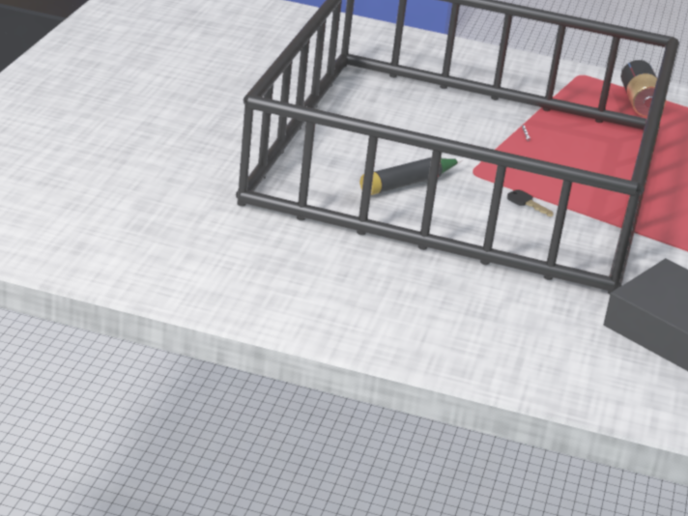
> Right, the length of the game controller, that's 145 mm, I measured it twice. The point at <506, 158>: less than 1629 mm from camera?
yes
